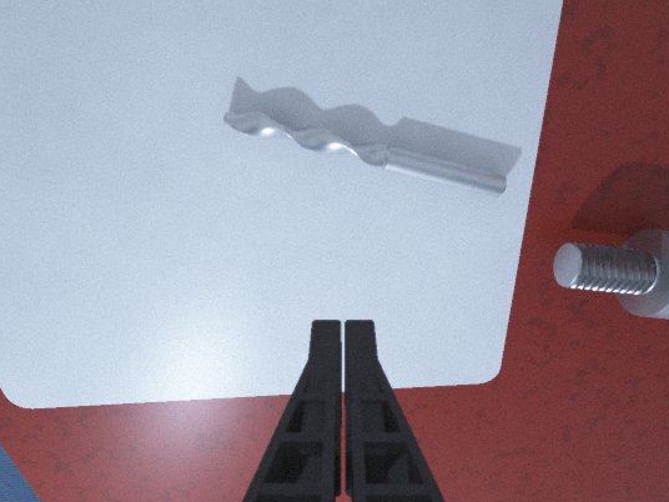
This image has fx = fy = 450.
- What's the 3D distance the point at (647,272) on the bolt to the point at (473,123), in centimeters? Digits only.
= 9.5
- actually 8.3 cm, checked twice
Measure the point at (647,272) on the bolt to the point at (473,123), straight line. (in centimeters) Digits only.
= 8.3
